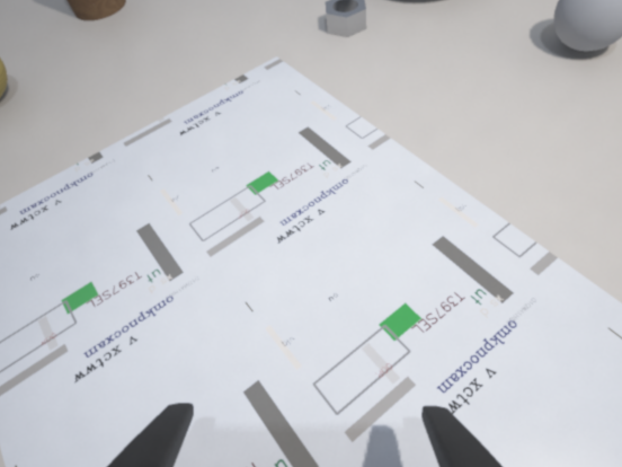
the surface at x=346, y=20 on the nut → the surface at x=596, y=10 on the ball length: 14 centimetres
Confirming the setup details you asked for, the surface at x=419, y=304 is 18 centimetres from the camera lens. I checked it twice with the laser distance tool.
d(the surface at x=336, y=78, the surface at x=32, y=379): 22 centimetres
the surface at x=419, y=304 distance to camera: 18 centimetres
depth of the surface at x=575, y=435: 15 centimetres
